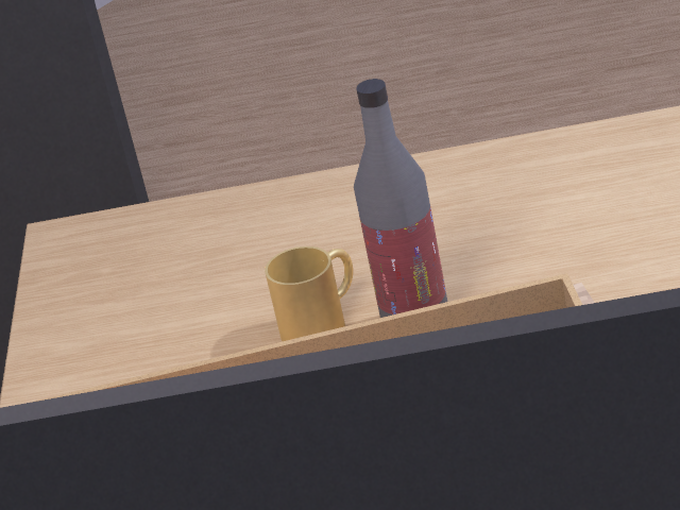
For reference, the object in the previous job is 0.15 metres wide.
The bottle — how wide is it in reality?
The bottle has a width of 0.07 metres.

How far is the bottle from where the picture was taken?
Relative to the camera, the bottle sits at a depth of 2.05 metres.

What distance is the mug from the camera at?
The range from the camera to the mug is 2.13 metres.

